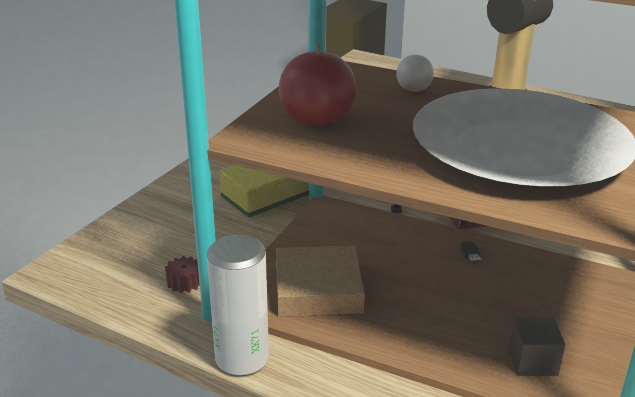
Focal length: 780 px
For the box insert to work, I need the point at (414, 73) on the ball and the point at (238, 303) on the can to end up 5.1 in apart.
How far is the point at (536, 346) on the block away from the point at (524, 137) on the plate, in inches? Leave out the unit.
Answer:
7.8
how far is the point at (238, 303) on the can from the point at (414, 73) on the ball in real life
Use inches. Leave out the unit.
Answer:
12.1
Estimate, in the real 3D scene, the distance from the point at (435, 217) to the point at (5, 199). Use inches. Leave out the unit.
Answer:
84.2
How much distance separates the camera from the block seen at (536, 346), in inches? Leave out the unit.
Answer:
28.5
